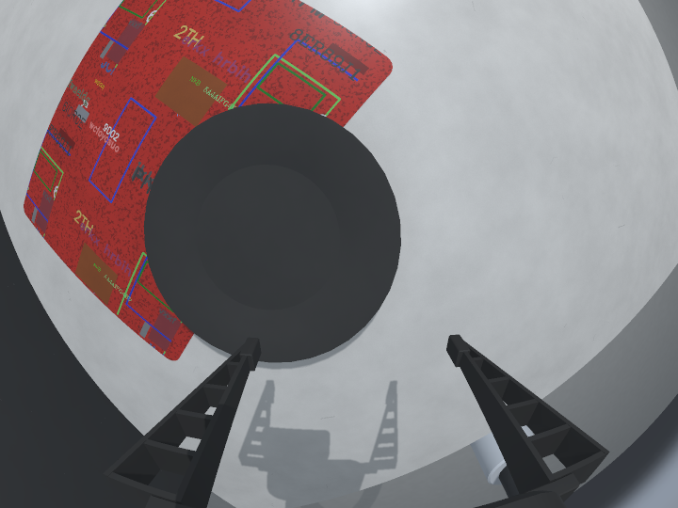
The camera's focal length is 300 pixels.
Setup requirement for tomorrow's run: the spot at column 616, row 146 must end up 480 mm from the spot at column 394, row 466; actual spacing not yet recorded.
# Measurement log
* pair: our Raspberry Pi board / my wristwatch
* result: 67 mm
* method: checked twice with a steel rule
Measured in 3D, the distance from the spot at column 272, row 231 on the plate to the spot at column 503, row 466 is 400 mm.
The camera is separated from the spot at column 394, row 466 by 285 mm.
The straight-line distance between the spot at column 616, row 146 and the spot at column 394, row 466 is 439 mm.
